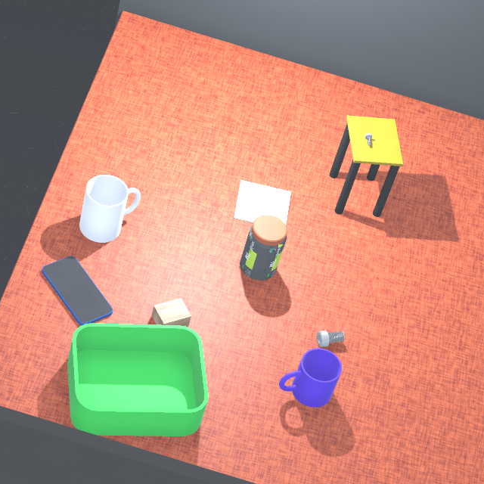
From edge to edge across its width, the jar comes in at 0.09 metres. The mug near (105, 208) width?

about 0.11 metres

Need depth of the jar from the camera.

about 4.04 metres

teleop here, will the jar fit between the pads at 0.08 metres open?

nope

